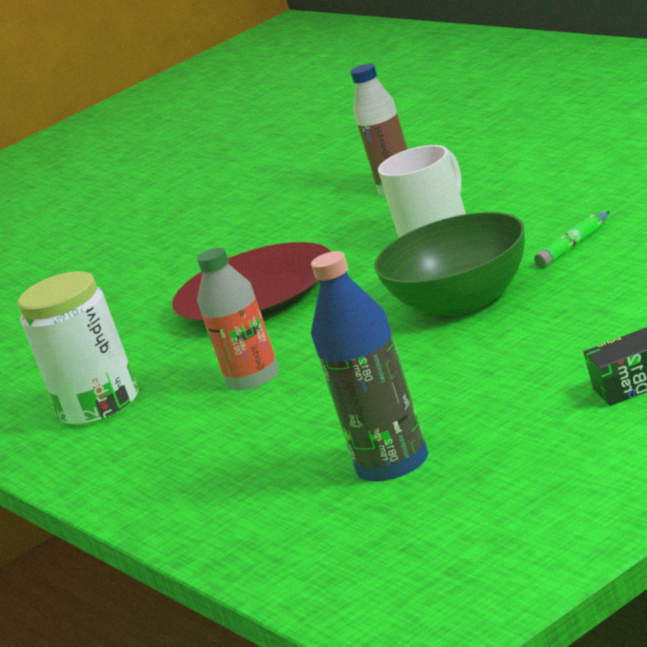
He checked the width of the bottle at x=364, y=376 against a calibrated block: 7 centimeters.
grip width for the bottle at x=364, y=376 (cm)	7
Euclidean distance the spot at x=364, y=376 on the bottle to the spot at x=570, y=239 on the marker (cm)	48
